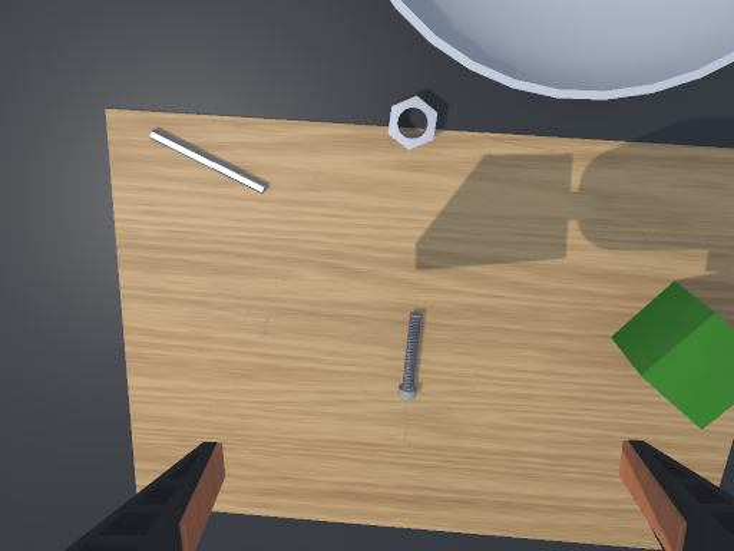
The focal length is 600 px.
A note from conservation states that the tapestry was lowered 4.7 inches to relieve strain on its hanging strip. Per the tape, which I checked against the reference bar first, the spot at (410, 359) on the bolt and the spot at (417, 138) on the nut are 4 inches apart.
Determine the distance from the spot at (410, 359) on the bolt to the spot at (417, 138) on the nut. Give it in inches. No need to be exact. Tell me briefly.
Straight line: 4 inches.
